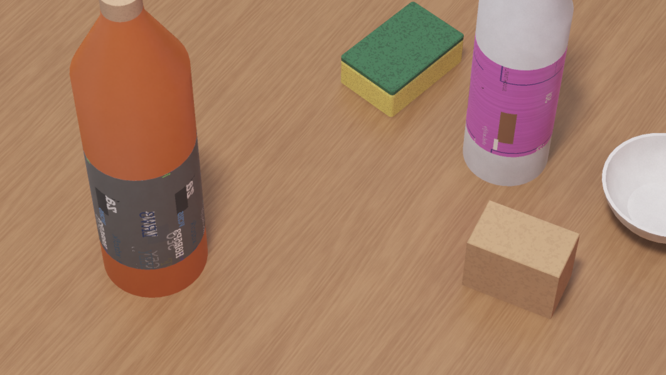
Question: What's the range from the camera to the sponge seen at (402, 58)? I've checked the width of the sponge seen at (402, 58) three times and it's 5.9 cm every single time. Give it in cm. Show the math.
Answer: True size ≈ 5.9 cm, as given
Edge pixels: (377, 27), (426, 88)
Size in pixels = √((426 - 377)² + (88 - 27)²) = 78 px
Focal length ≈ 1580 px
Distance = focal length · true size / size in pixels = 1580 · 5.9 / 78 = 119.5 cm
